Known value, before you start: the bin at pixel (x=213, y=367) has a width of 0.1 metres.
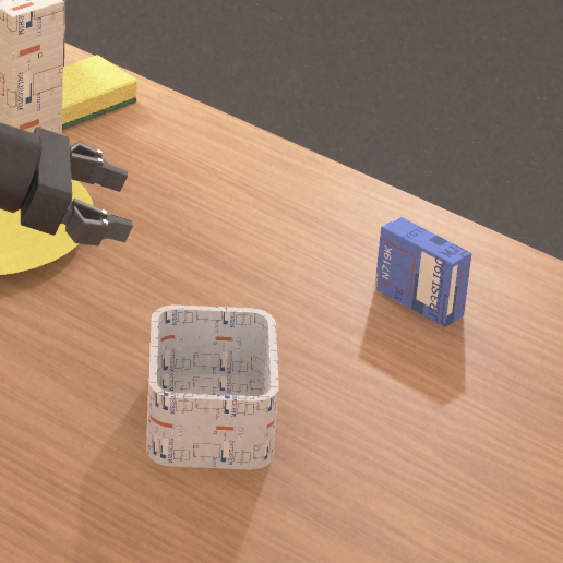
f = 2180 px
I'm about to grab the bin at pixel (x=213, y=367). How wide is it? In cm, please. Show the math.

Real size = 10.0 cm (your figure)
Answer: 10.0 cm
